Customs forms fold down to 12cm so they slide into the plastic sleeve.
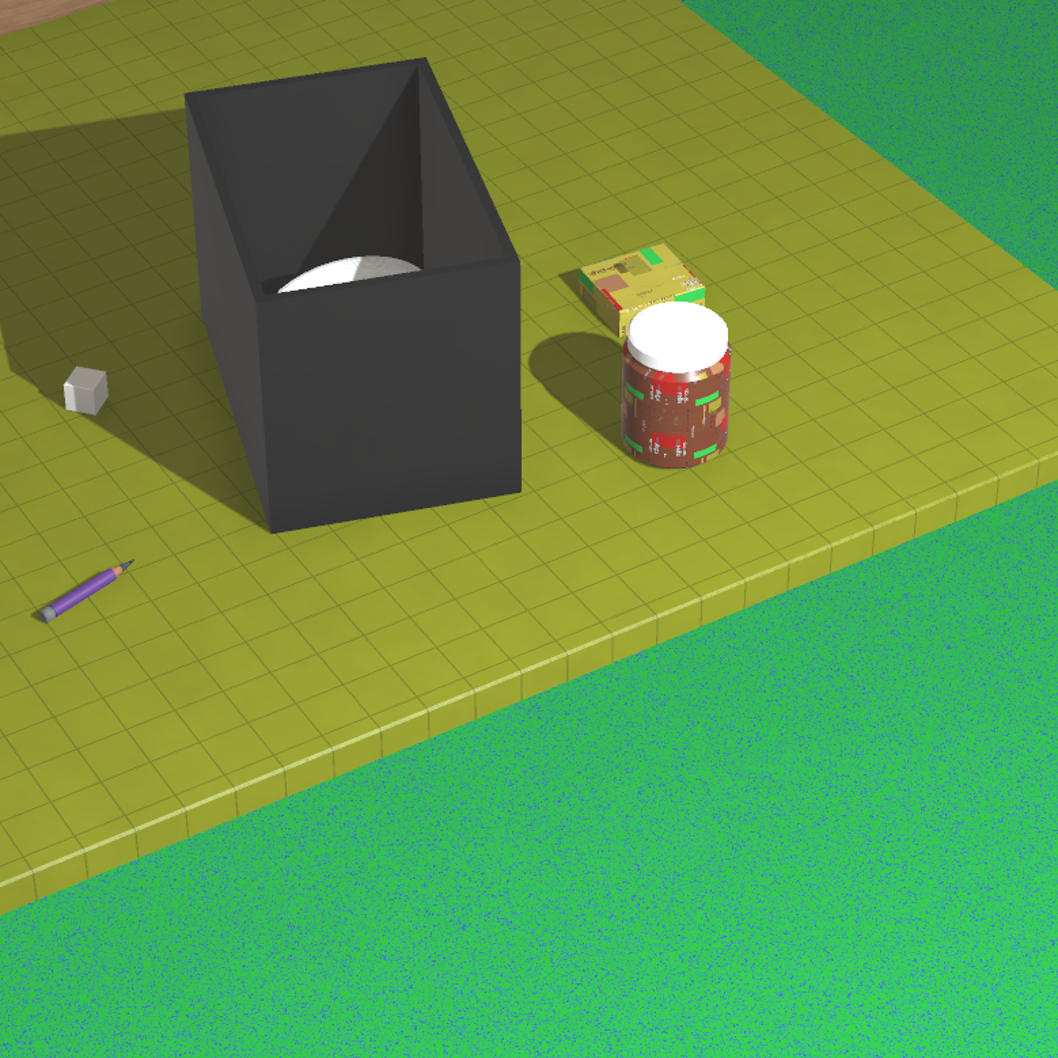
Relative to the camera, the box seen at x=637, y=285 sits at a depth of 271cm.
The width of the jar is 8cm.
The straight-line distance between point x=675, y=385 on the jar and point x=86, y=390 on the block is 48cm.
